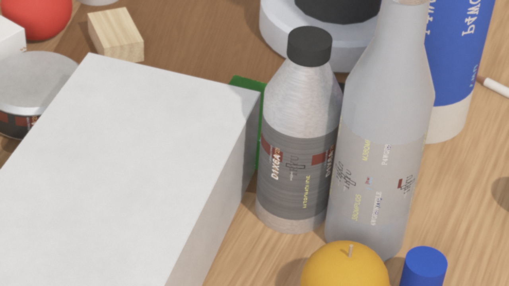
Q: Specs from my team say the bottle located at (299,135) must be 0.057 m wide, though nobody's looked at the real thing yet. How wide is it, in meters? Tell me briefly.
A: roughly 0.054 m
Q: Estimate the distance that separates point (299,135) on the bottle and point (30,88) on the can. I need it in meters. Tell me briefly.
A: 0.248 m
